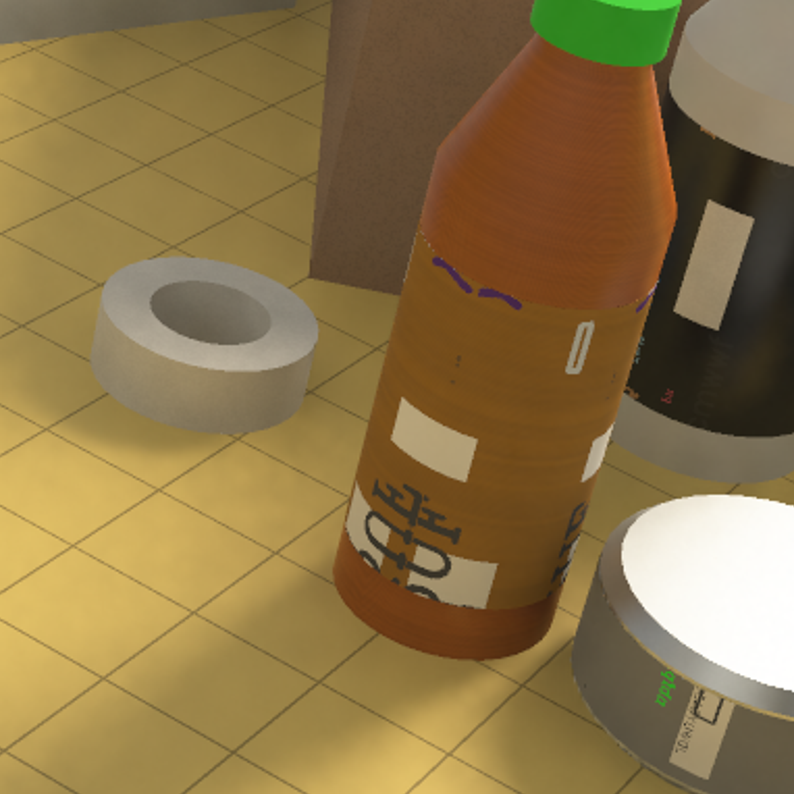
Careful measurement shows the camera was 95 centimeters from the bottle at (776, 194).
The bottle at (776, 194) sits 95 centimeters from the camera.
